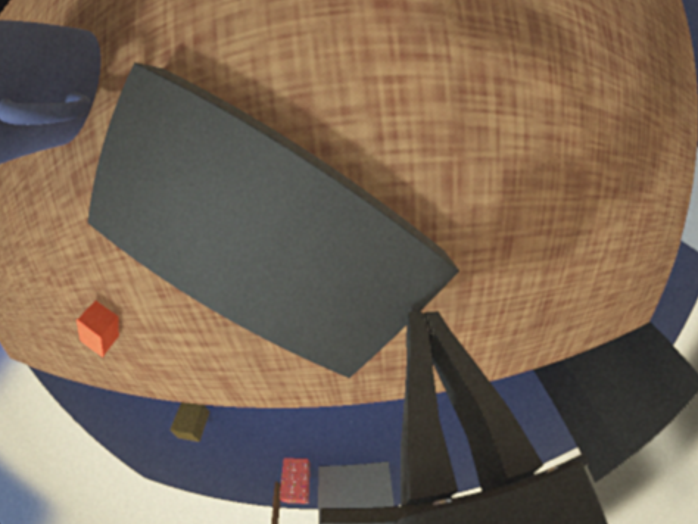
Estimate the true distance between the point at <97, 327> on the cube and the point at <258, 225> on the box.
Approximately 8 inches.

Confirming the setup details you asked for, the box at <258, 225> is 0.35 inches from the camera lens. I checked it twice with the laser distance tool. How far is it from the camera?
It looks closer to 5 inches, so I'd double-check that 0.35 inches.

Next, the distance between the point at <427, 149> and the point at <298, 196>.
Around 3 inches.

